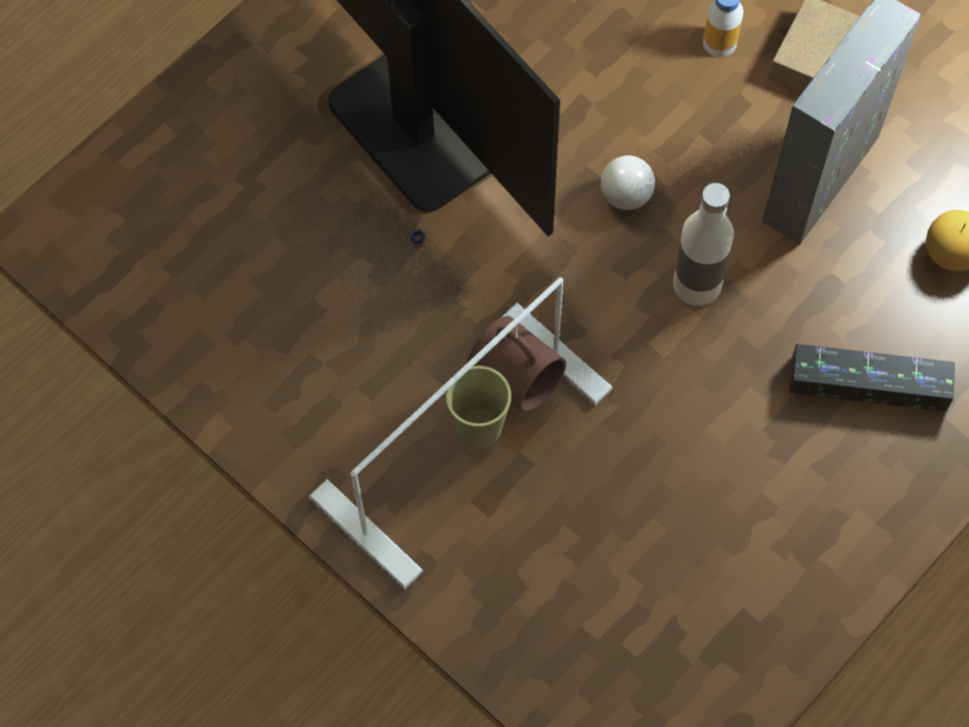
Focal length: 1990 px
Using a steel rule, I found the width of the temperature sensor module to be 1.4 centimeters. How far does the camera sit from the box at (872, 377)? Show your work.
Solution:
Real size ~ 5.7 cm
Opposite edges: (869, 401), (875, 353)
Size in the image = sqrt((875 - 869)**2 + (401 - 353)**2) = 48 px
Distance from the camera = focal length * real size / size in the image = 1990 * 5.7 / 48 = 236.3 cm
